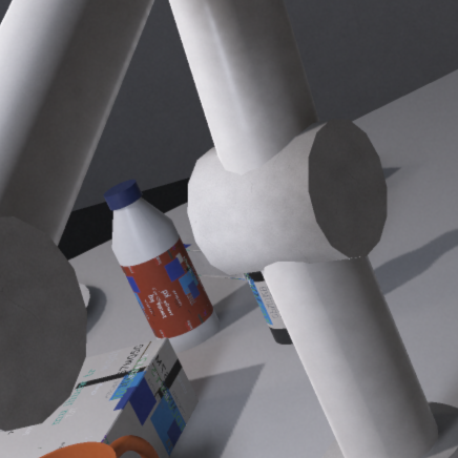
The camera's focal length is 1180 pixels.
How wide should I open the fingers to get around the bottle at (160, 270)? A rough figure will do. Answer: Approximately 6 centimeters
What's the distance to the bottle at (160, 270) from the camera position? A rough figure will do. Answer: Approximately 99 centimeters
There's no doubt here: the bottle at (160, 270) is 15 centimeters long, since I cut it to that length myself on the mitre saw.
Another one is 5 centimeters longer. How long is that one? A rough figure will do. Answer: 20 centimeters
